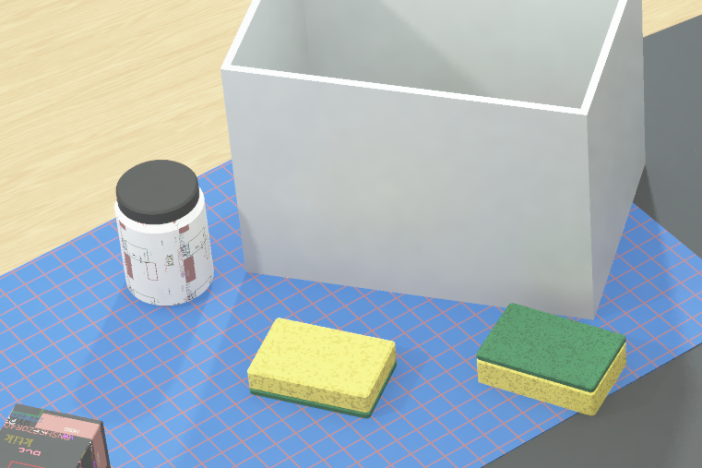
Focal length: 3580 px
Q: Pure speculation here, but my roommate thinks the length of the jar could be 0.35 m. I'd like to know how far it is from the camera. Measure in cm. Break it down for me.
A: Actual size ≈ 12.2 cm
Edge pixels: (153, 160), (174, 305)
Size in pixels = sqrt((174 - 153)^2 + (305 - 160)^2) = 147 px
Depth = focal length * actual size / size in pixels = 3580 * 12.2 / 147 = 297.1 cm
